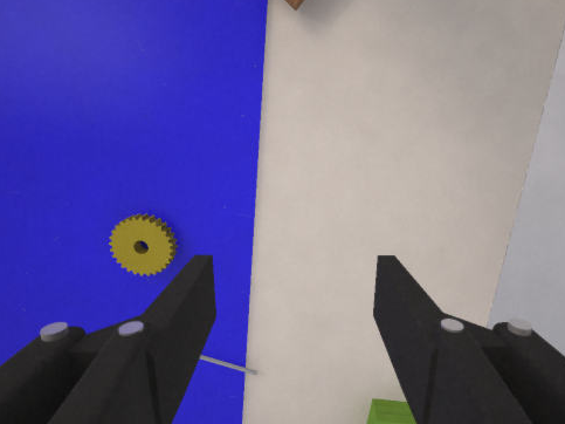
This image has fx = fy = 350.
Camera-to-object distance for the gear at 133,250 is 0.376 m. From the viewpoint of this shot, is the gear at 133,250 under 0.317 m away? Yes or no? no
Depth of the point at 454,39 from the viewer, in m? around 0.317 m
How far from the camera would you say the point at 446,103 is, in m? around 0.331 m
